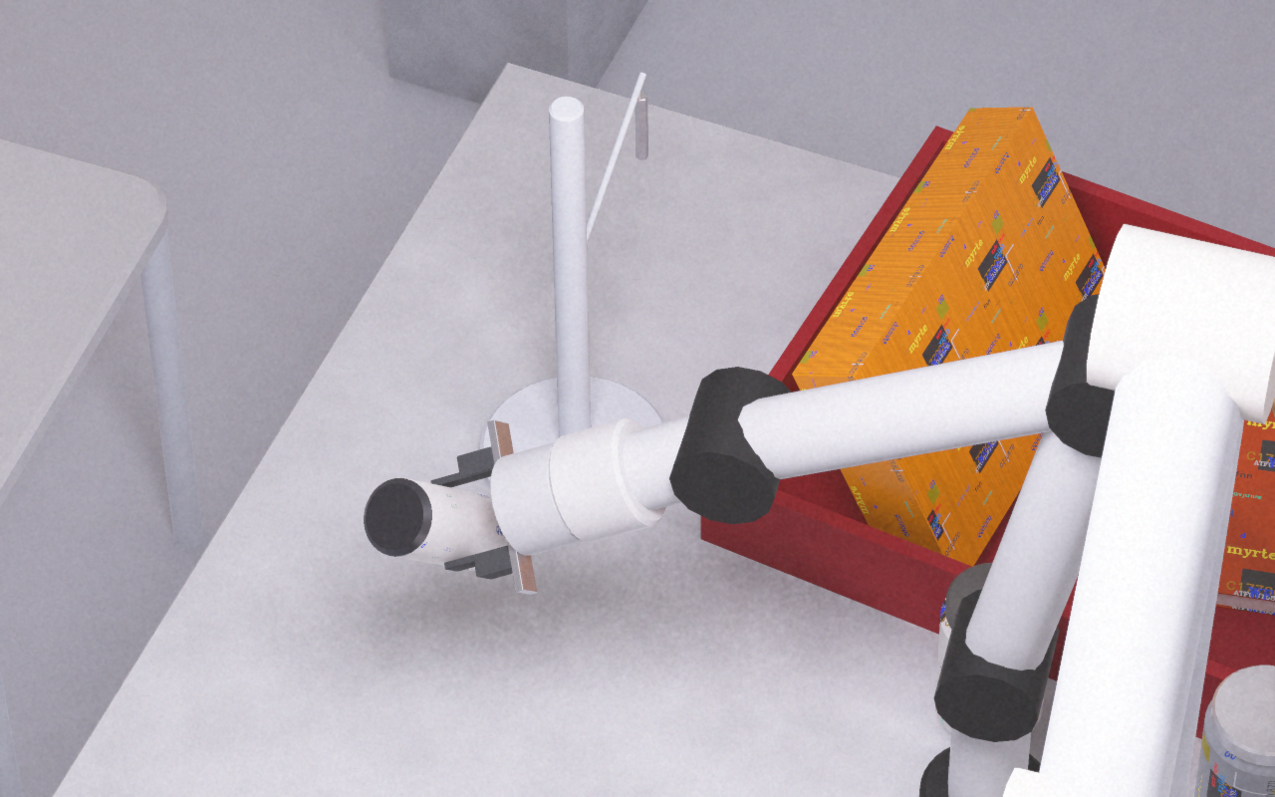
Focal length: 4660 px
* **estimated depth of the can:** 3.12 m
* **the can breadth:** 0.05 m
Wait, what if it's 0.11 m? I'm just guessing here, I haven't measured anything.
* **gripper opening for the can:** 0.05 m
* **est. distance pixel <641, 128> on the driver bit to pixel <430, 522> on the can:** 0.44 m
